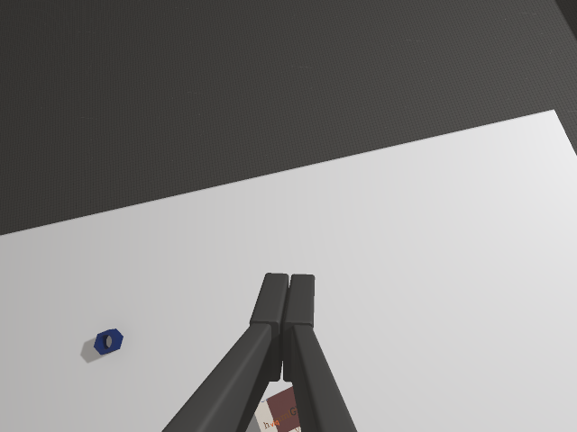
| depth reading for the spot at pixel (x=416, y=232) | 23.4 cm. |
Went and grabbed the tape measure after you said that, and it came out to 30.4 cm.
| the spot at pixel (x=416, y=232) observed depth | 30.4 cm. |
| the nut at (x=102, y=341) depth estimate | 32.5 cm. |
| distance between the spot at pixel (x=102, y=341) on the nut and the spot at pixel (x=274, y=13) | 155.8 cm. |
